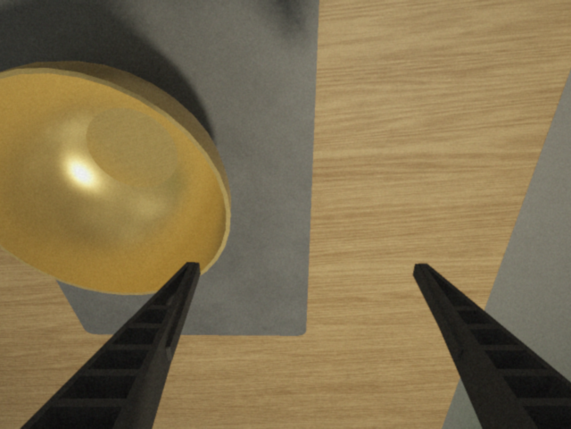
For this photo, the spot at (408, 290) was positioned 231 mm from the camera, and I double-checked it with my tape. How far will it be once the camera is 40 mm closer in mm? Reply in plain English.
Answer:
Going by the figure you gave, it's 191 mm.
